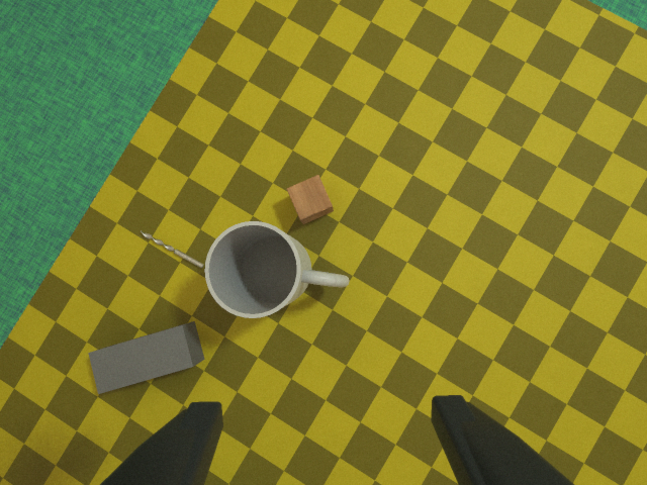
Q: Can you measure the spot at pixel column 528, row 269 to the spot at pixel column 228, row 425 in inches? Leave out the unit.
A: 12.8
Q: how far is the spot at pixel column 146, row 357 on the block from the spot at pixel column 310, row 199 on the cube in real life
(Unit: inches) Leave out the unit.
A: 8.2
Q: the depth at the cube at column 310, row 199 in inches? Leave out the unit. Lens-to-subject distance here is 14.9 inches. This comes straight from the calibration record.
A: 14.9
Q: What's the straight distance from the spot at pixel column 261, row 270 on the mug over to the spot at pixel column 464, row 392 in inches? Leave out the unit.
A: 9.2
